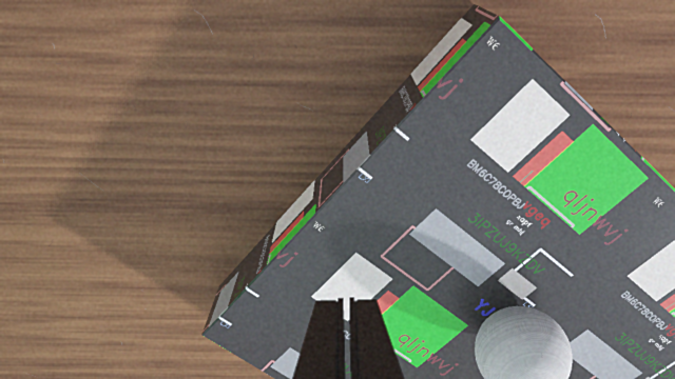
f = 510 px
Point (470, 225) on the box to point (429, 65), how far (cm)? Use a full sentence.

The straight-line distance between point (470, 225) on the box and point (429, 65) is 7 cm.

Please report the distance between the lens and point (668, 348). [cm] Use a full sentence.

The camera is separated from point (668, 348) by 24.8 cm.

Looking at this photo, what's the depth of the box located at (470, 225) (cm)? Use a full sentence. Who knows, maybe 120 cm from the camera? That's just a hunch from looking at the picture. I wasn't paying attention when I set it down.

The depth at the box located at (470, 225) is 21.9 cm.

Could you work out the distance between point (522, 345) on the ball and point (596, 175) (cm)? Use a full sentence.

From point (522, 345) on the ball to point (596, 175) it is 7.5 cm.

